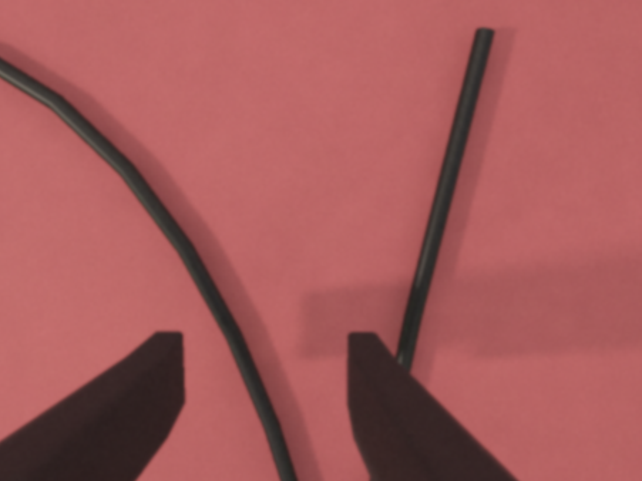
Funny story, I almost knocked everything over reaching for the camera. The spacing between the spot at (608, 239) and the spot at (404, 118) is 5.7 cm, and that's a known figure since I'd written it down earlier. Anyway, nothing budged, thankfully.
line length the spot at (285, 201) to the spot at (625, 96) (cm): 8.4
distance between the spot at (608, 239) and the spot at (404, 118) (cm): 5.7
